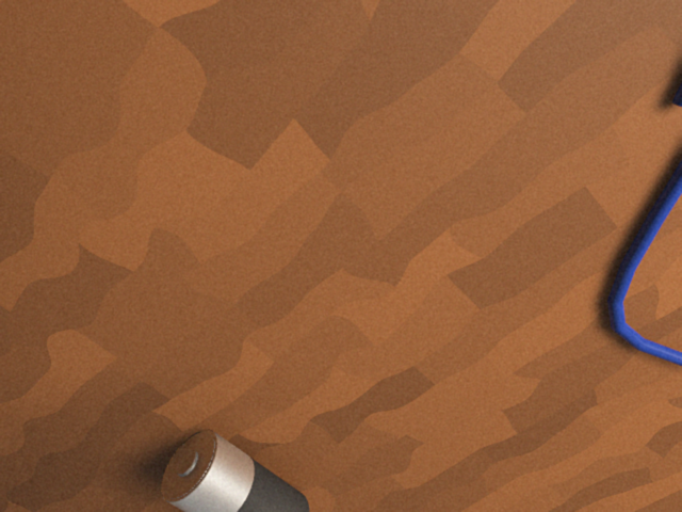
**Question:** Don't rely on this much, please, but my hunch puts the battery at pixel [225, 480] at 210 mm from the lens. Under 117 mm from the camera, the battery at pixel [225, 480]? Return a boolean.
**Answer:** false

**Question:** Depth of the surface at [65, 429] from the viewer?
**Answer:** 197 mm

